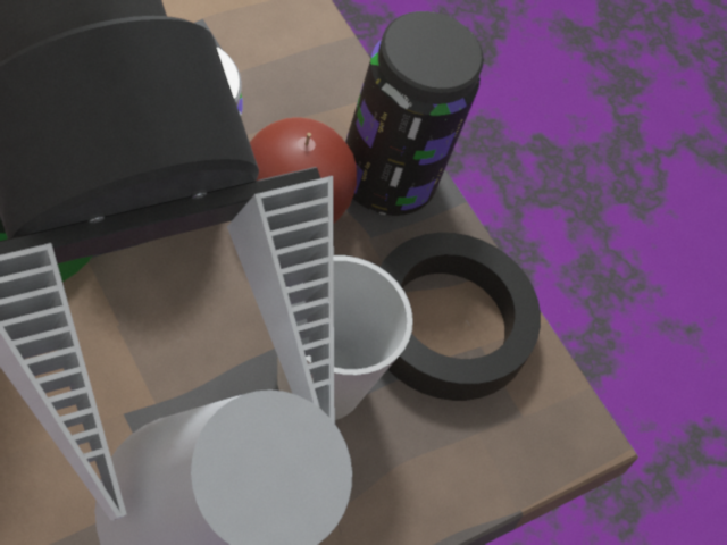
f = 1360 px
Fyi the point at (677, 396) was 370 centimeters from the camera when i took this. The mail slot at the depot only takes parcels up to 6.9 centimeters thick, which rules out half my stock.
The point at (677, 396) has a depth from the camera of 370 centimeters.
